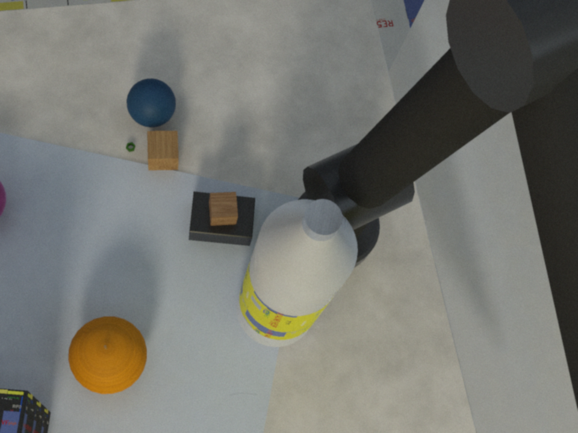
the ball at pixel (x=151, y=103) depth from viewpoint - 97 cm
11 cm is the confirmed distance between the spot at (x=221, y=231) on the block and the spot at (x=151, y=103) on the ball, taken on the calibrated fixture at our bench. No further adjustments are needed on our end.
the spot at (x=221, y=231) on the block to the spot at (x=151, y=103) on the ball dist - 11 cm
